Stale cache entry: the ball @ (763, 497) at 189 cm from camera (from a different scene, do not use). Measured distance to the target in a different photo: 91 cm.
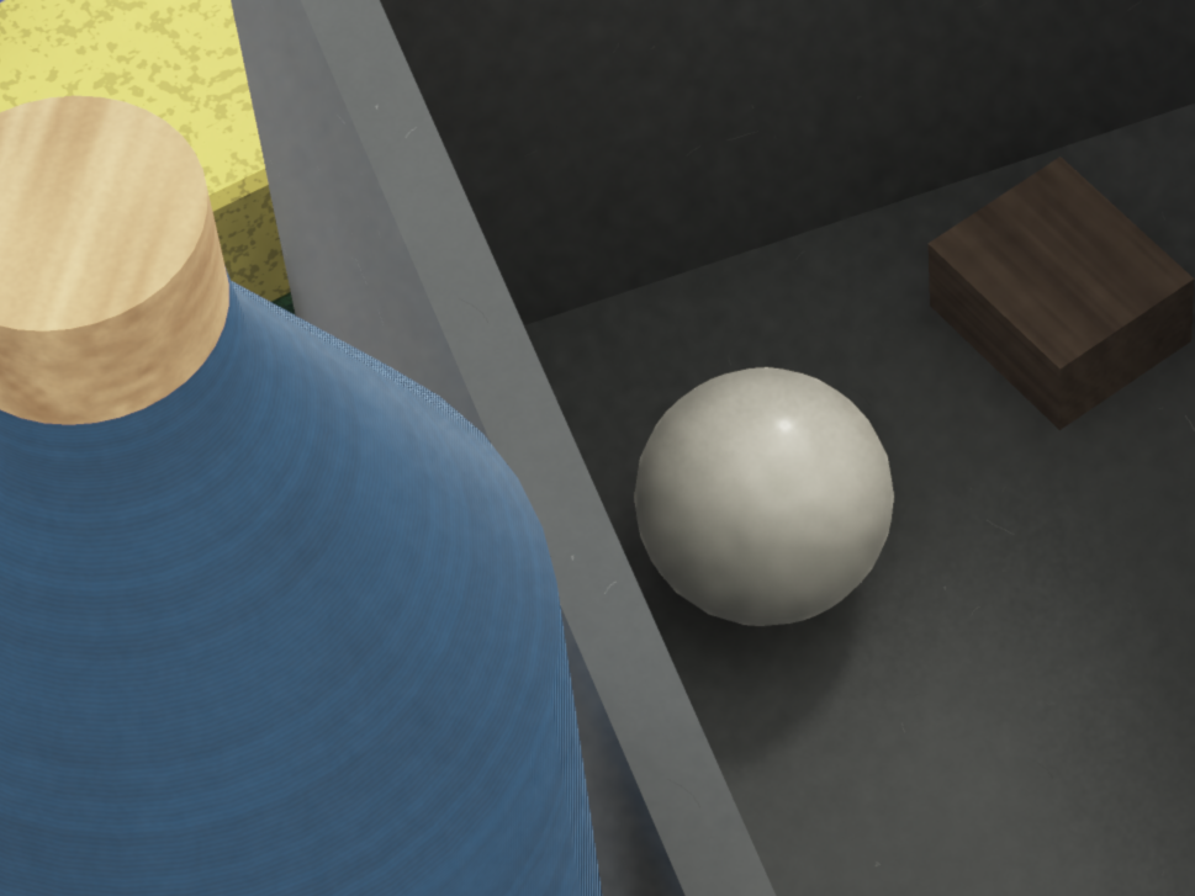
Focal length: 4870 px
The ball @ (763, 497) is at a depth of 79 cm.
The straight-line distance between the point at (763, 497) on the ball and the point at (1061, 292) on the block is 8 cm.
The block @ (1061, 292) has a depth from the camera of 83 cm.
